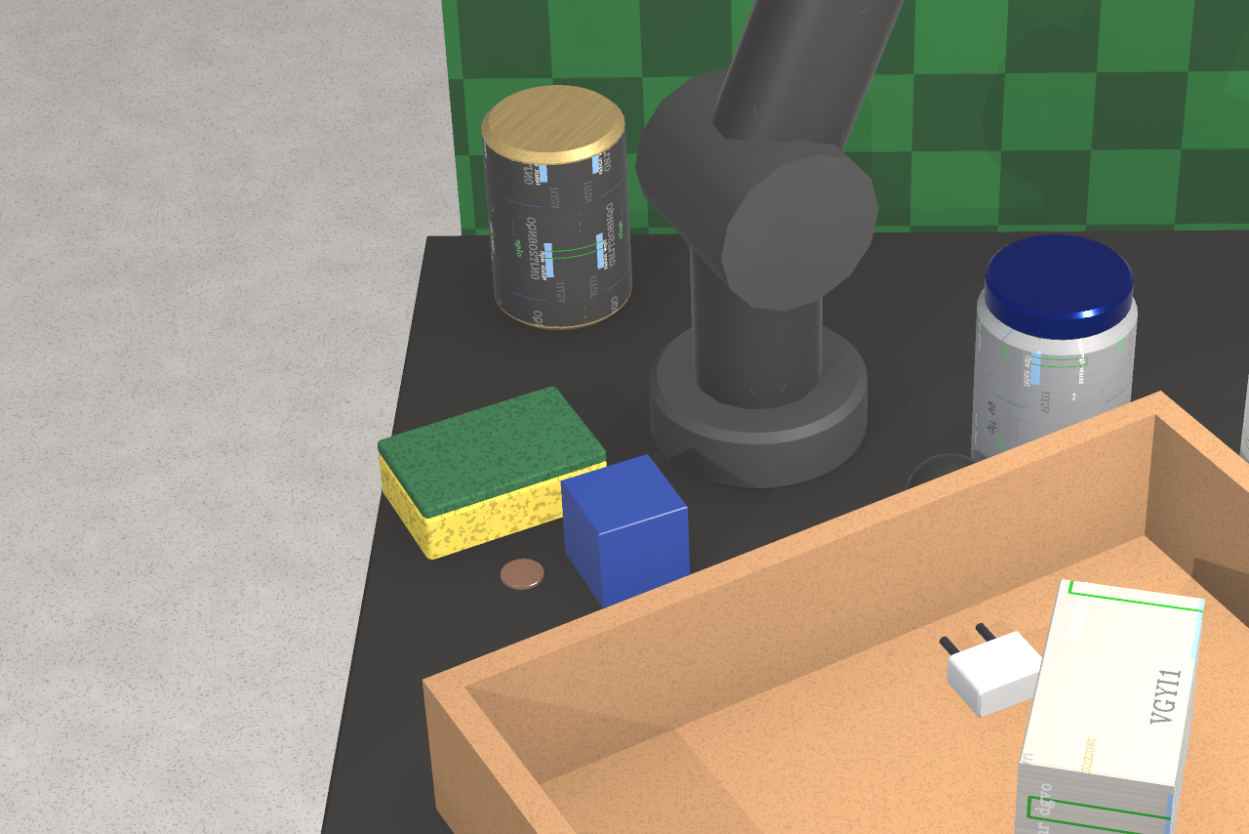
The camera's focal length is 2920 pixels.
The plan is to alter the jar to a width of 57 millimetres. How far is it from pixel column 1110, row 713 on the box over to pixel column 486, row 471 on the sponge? Going straight from pixel column 1110, row 713 on the box to pixel column 486, row 471 on the sponge covers 354 millimetres.
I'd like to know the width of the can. The physical width of the can comes out to 72 millimetres.
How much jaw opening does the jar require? The jar has a width of 73 millimetres.
